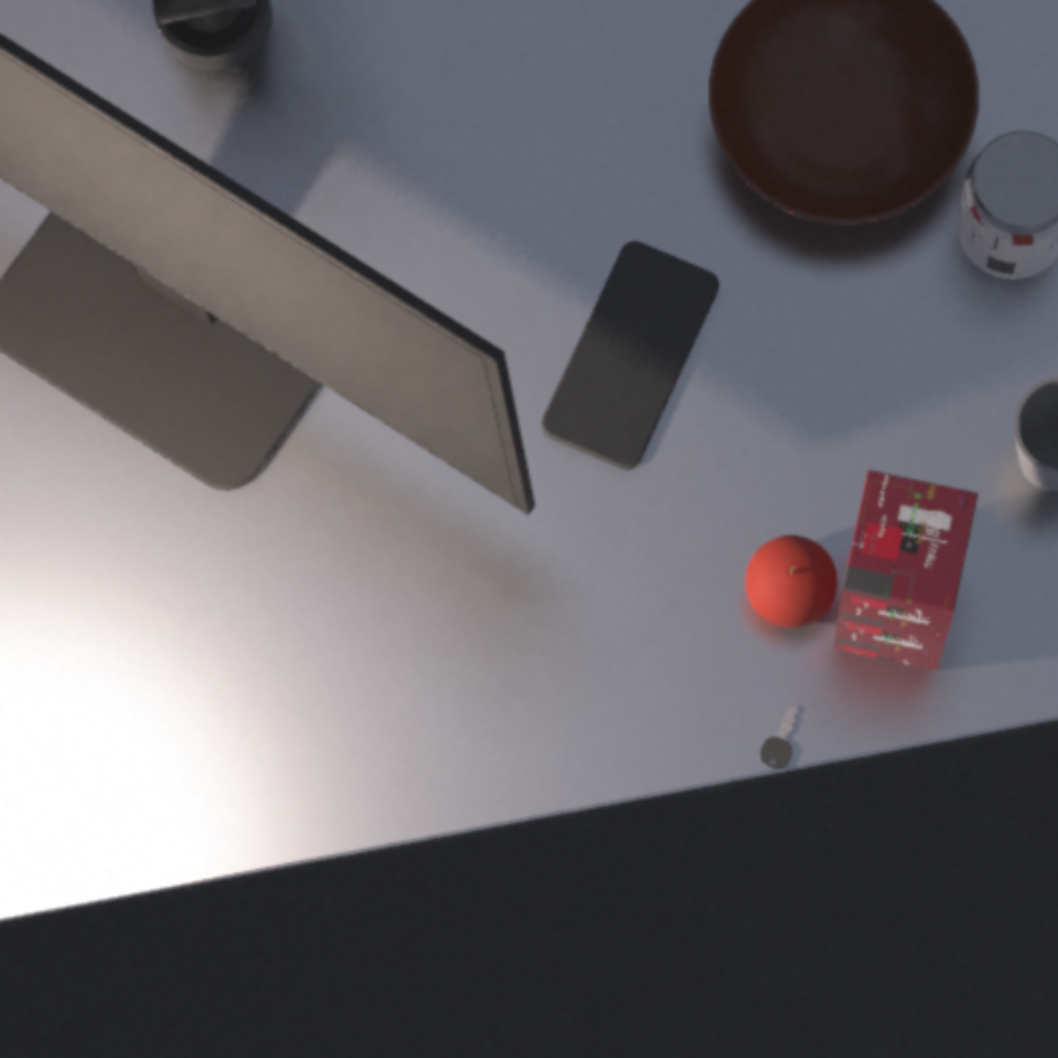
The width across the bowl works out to 0.18 m.
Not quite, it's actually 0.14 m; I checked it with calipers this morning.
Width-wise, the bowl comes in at 0.14 m.
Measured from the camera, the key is 1.93 m away.
